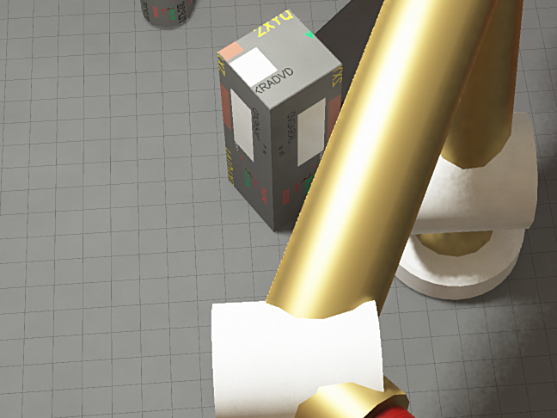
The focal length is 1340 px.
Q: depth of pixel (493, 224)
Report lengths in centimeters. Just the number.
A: 113.1
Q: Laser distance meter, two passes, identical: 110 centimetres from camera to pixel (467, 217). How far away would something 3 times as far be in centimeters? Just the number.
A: 330
